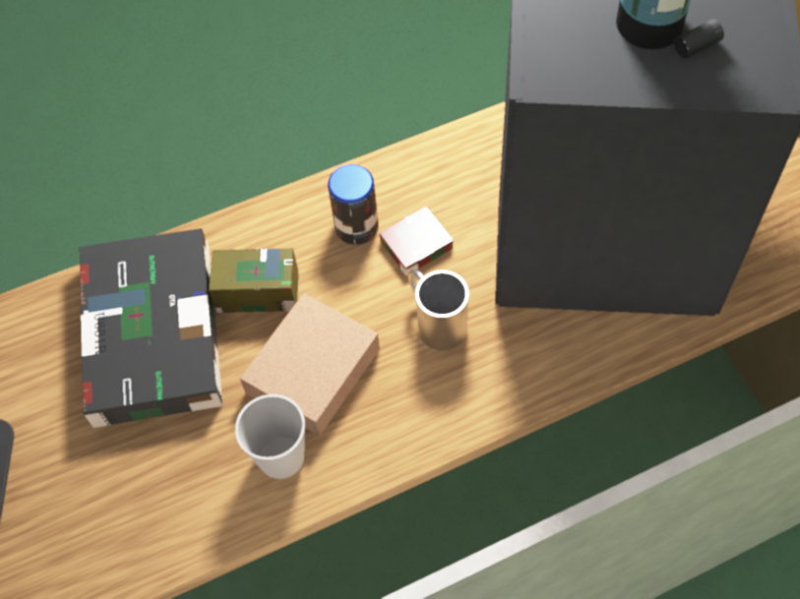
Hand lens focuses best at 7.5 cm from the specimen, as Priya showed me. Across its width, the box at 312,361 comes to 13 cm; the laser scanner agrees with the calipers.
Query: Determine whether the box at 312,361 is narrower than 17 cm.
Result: Yes.
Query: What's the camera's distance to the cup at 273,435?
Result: 151 cm.
